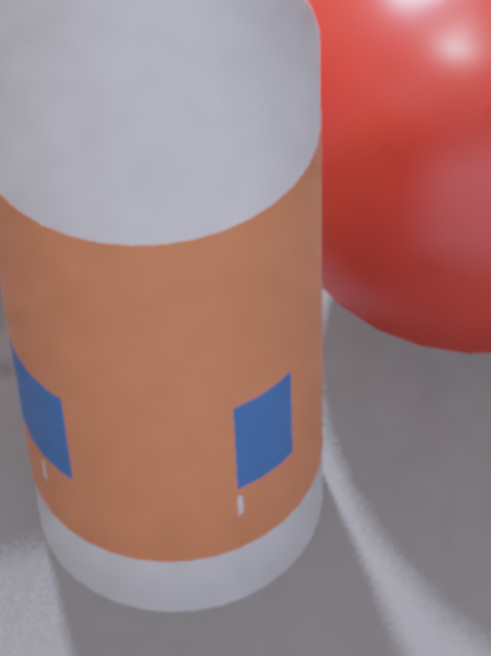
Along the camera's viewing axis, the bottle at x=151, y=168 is 28.5 cm out.
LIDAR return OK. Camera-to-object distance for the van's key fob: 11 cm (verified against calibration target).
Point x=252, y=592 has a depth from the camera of 36.7 cm.
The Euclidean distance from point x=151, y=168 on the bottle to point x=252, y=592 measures 10.8 cm.
